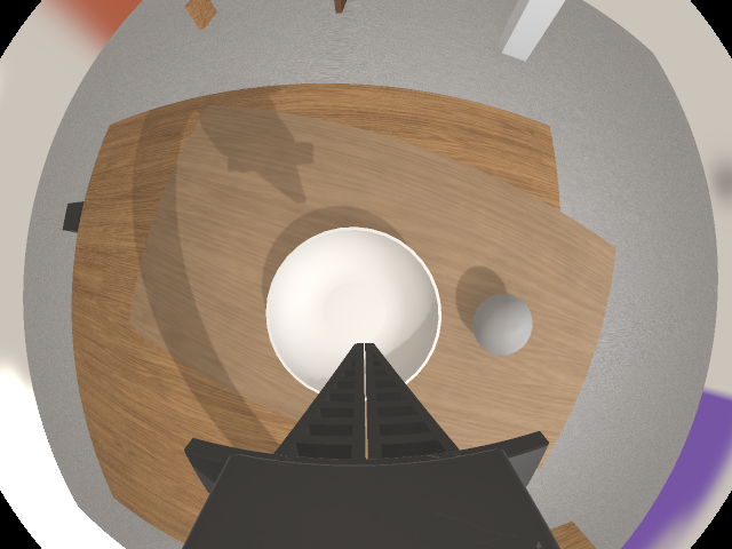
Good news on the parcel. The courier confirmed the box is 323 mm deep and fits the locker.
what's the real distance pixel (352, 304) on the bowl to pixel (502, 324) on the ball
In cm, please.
It comes to 15.8 centimeters.

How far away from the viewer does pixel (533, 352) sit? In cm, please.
Maybe 28.5 centimeters.

